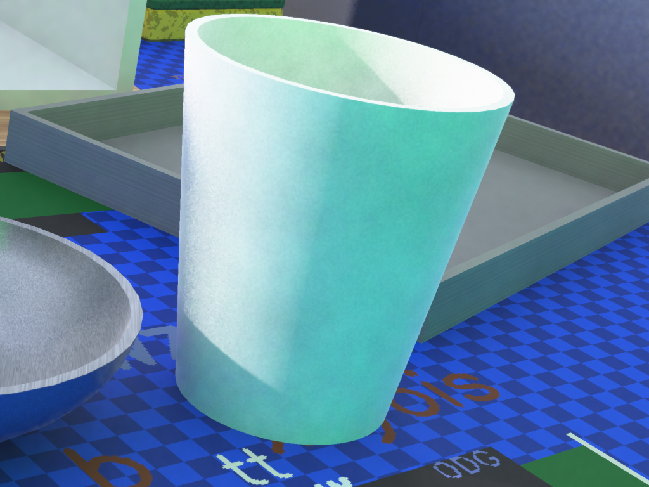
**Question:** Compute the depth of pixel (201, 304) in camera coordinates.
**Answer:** 36.1 centimetres

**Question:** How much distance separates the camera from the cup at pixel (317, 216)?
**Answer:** 33.5 centimetres

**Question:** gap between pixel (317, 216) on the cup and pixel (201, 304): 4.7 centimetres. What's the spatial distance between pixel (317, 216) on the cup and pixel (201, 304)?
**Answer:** 4.7 centimetres

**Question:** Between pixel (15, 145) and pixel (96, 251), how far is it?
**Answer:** 8.6 centimetres

